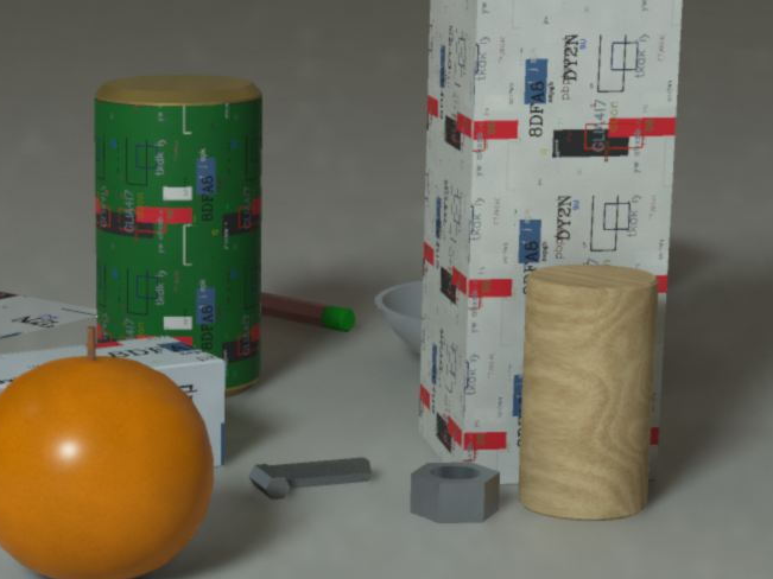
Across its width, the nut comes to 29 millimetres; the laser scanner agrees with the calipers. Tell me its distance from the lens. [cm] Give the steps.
Physical size ≈ 2.9 cm (given)
Edge pixels: (411, 492), (499, 492)
Apparent size = 499 - 411 = 88 px
Focal length ≈ 2410 px
Distance from the camera = focal length · physical size / apparent size = 2410 · 2.9 / 88 = 79.4 cm
